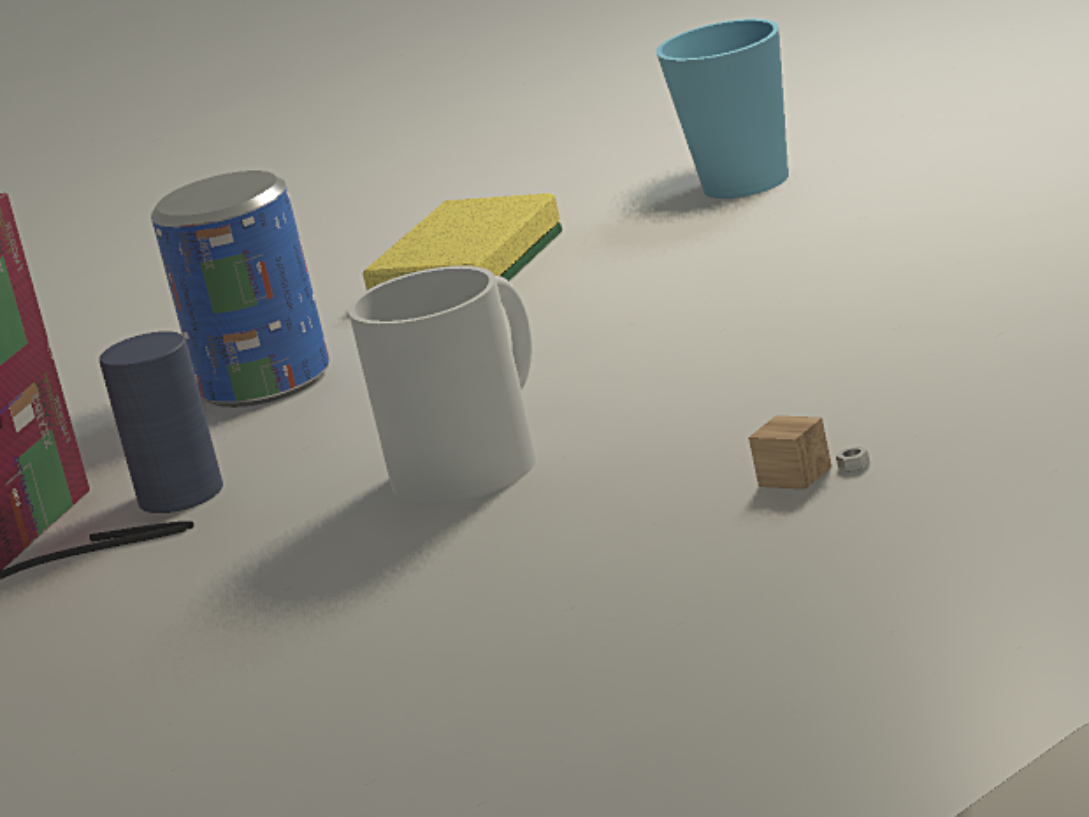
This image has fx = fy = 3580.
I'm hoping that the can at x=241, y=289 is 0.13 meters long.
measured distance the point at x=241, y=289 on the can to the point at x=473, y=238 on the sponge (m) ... 0.18
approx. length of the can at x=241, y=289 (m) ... 0.12
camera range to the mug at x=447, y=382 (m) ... 1.69
